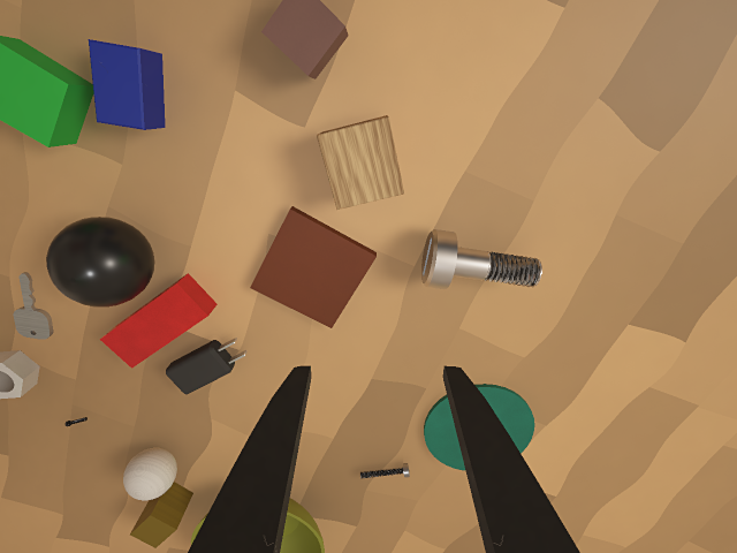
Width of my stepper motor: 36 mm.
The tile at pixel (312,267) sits 275 mm from the camera.
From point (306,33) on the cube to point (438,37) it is 77 mm.
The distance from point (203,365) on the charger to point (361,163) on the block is 191 mm.
